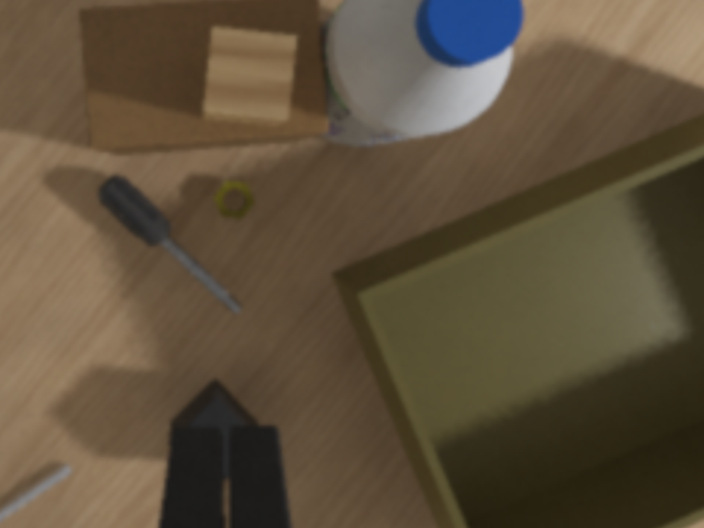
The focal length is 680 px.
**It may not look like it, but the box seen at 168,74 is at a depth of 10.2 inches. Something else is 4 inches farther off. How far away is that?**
14.2 inches

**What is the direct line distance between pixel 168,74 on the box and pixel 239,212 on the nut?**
4.4 inches

